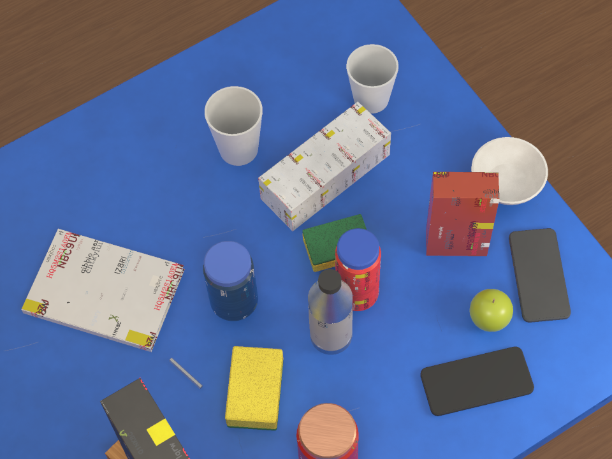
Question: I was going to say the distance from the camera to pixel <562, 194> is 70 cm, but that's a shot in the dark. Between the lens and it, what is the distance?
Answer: Roughly 278 cm.

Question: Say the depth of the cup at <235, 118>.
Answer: Roughly 203 cm.

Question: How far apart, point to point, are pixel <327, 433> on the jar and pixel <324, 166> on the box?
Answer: Roughly 42 cm.

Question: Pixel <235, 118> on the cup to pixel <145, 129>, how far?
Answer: Roughly 15 cm.

